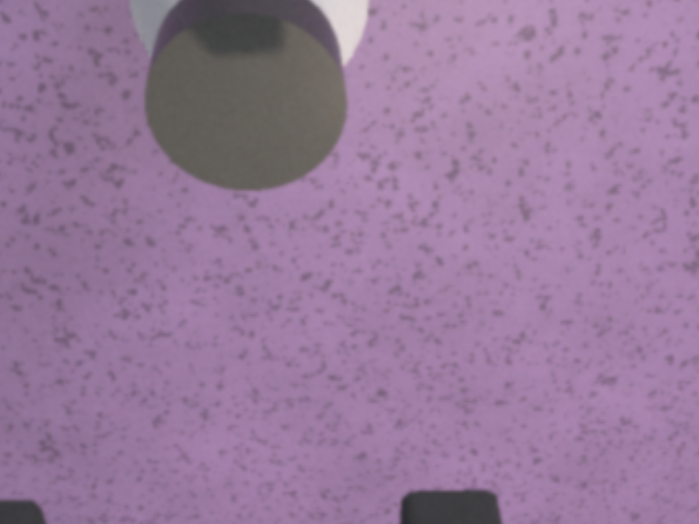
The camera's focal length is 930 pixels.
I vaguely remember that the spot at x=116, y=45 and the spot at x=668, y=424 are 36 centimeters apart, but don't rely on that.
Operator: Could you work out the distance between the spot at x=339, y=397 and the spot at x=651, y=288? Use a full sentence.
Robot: The Euclidean distance from the spot at x=339, y=397 to the spot at x=651, y=288 measures 12.1 centimeters.
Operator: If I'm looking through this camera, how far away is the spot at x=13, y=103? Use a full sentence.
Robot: Along the camera's viewing axis, the spot at x=13, y=103 is 26.9 centimeters out.
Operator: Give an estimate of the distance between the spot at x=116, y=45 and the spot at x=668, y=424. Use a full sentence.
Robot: The straight-line distance between the spot at x=116, y=45 and the spot at x=668, y=424 is 26.2 centimeters.
